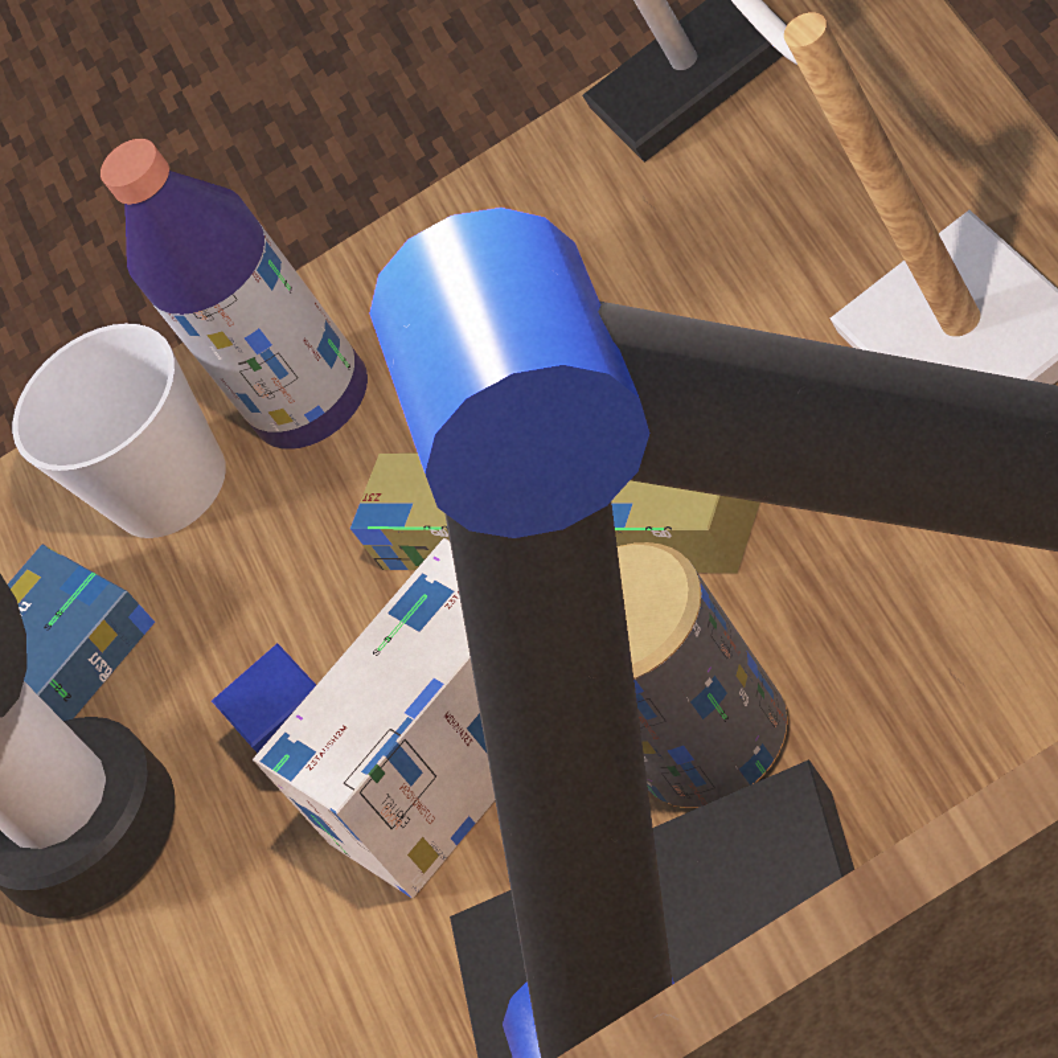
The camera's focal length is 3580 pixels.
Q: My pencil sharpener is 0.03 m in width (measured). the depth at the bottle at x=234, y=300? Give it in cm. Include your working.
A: Physical size ≈ 6.5 cm
Edge pixels: (175, 330), (278, 247)
Apparent size = √((278 − 175)² + (330 − 247)²) = 132 px
Distance from the camera = focal length × physical size / apparent size = 3580 × 6.5 / 132 = 176.3 cm
